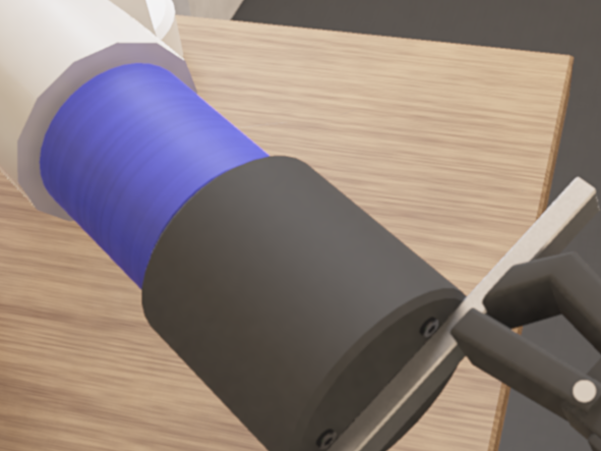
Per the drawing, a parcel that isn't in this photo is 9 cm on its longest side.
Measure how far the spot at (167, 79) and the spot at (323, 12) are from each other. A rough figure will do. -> 168 cm
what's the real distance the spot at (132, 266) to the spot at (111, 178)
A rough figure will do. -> 2 cm
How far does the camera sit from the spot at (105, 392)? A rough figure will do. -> 42 cm
